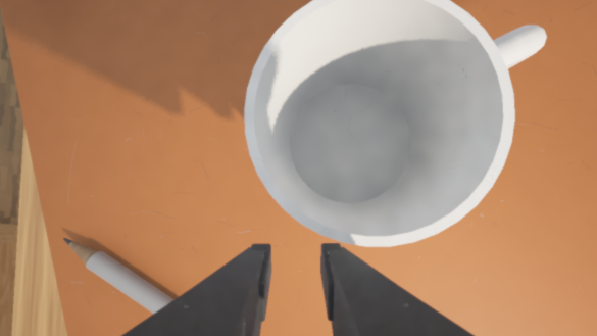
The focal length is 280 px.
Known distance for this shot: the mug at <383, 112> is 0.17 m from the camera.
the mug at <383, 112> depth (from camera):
0.17 m
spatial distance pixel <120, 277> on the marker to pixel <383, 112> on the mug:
0.19 m
